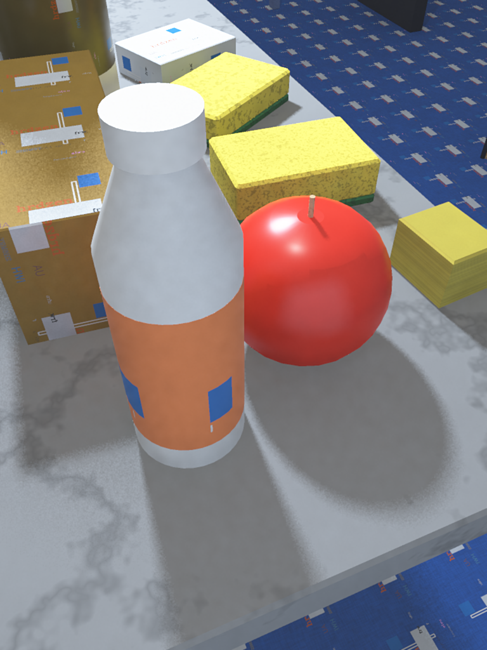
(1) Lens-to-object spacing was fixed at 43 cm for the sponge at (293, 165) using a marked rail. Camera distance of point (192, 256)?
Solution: Depth: 20.6 cm.
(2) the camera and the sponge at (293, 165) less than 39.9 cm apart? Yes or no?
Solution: no
